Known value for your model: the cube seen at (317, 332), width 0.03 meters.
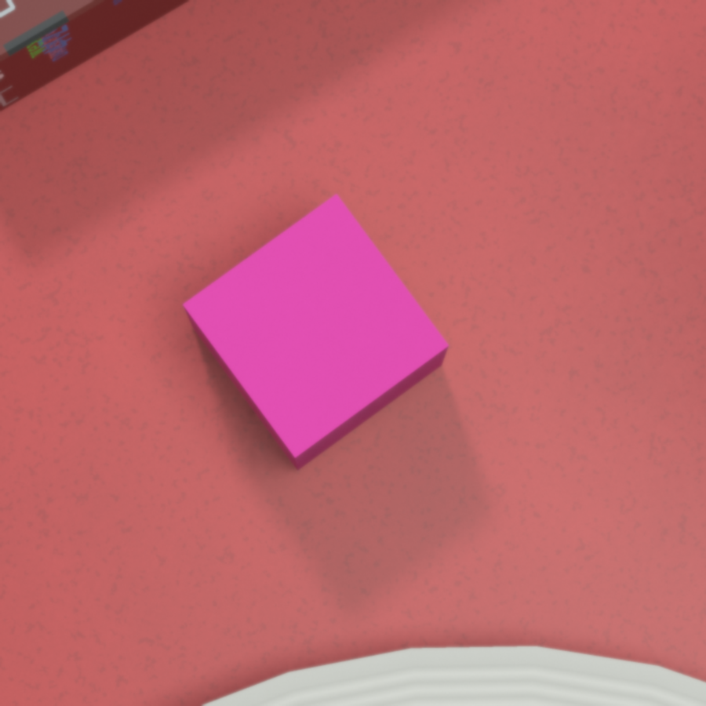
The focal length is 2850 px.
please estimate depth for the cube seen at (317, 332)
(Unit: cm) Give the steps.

Physical span = 3.0 cm (as stated)
Opposite edges: (238, 388), (395, 274)
Span in pixels = √((395 - 238)² + (388 - 274)²) = 194 px
Depth = focal length · physical span / span in pixels = 2850 · 3.0 / 194 = 44.1 cm
